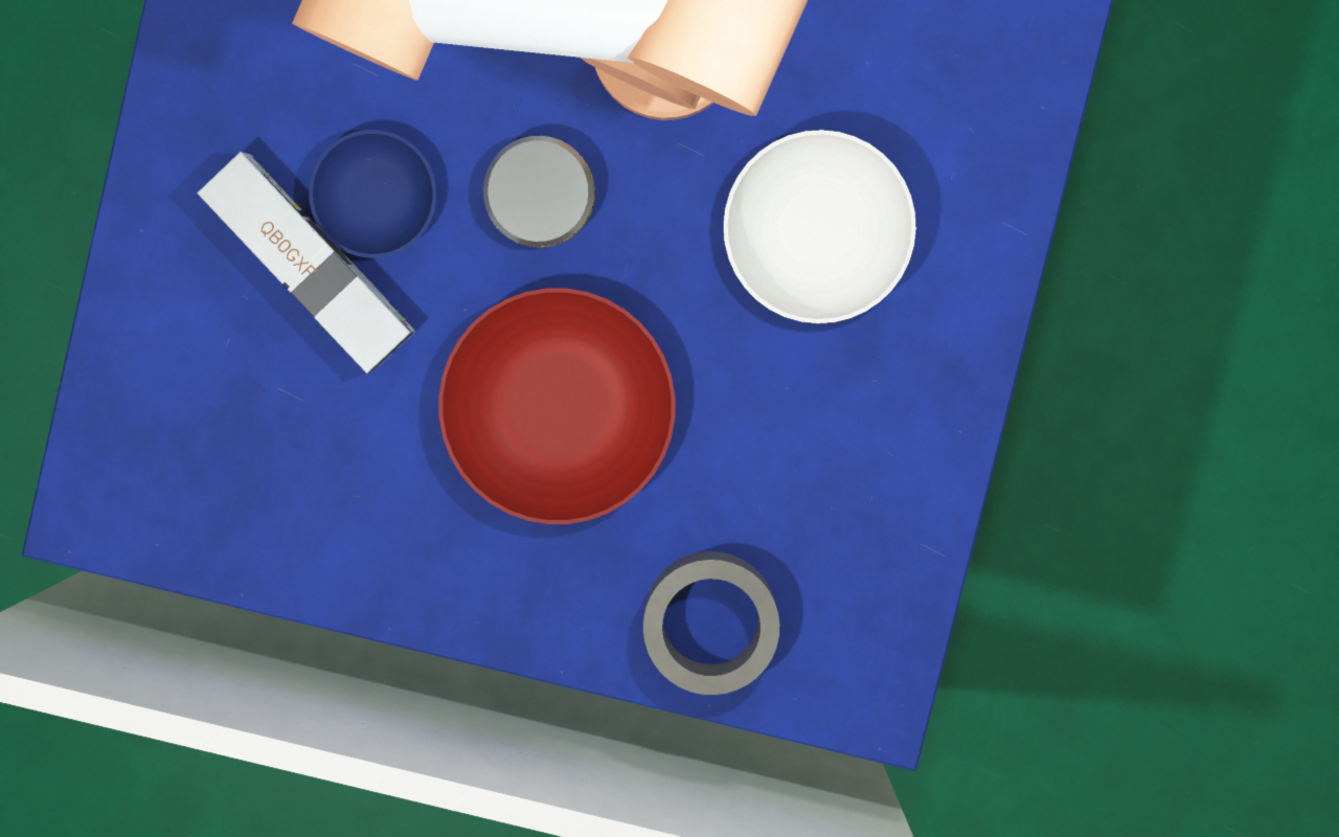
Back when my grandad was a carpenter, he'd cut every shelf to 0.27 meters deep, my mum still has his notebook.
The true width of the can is 0.09 meters.
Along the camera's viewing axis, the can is 1.57 meters out.
